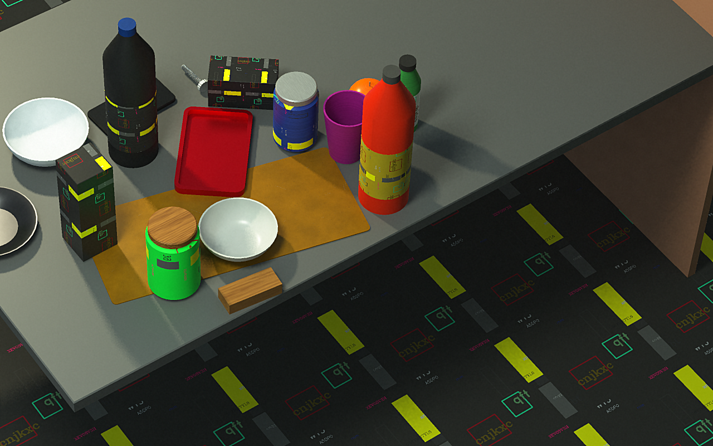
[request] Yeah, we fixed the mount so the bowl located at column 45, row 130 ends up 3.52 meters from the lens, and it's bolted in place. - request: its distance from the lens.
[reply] 3.52 meters.
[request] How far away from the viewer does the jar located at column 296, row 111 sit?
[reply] 3.44 meters.
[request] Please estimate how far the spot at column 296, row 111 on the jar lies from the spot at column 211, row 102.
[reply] 0.18 meters.
